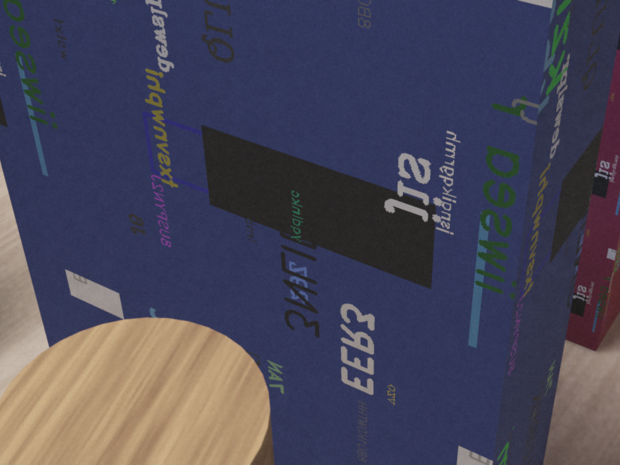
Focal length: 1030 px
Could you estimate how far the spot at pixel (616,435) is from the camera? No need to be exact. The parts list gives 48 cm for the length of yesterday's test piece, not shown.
approximately 40 cm
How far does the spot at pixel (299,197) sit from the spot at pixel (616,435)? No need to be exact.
approximately 19 cm
